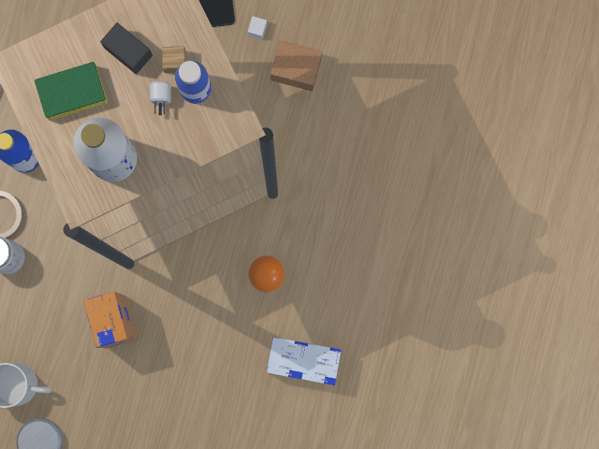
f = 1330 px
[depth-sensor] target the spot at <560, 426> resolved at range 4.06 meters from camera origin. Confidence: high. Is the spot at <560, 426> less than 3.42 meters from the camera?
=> nope
